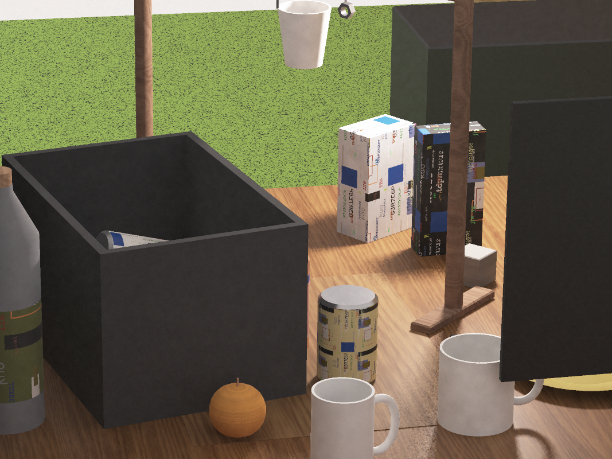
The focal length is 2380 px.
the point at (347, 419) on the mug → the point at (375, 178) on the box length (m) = 0.79
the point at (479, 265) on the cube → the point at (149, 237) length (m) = 0.45
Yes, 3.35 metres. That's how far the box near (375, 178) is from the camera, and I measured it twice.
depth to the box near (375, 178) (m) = 3.35
